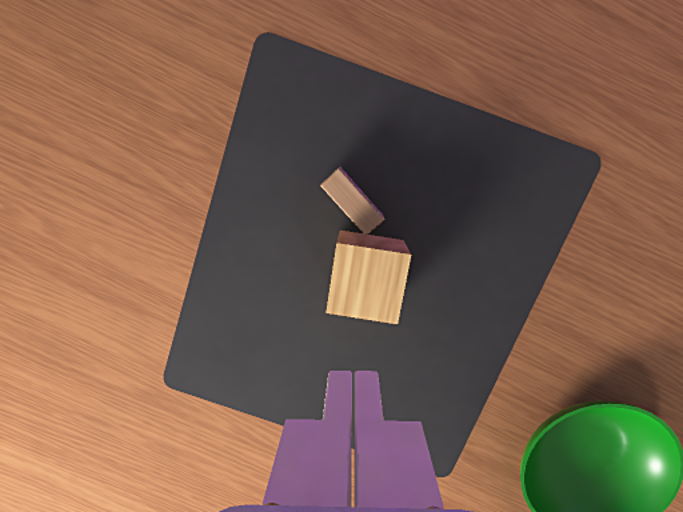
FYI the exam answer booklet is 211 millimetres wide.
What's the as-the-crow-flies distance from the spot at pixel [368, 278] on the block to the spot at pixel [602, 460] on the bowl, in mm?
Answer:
About 272 millimetres
